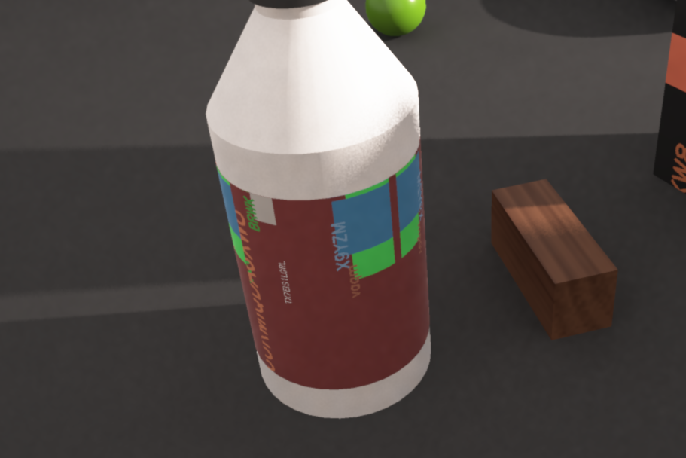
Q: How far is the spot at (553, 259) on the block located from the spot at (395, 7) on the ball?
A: about 273 millimetres
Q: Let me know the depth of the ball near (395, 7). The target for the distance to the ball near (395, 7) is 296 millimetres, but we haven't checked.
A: about 551 millimetres
